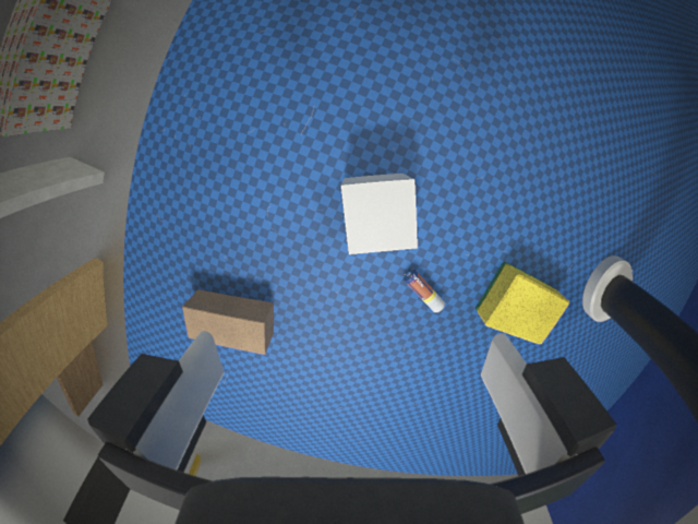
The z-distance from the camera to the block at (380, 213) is 19 cm.
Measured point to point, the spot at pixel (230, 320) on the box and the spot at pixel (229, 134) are 17 cm apart.
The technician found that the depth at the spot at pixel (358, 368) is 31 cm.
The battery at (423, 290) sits 25 cm from the camera.
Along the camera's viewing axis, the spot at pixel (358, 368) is 31 cm out.
